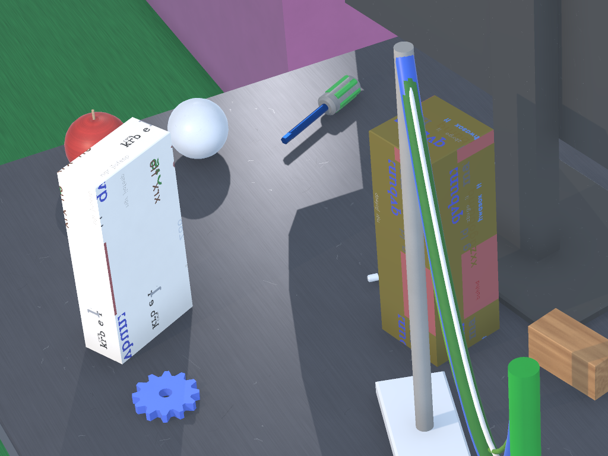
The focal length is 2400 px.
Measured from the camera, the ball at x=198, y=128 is 221cm away.
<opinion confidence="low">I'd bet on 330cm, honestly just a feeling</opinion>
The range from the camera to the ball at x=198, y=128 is 221cm.
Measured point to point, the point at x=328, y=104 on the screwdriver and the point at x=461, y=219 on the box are 39cm apart.
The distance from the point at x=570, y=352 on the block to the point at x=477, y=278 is 10cm.
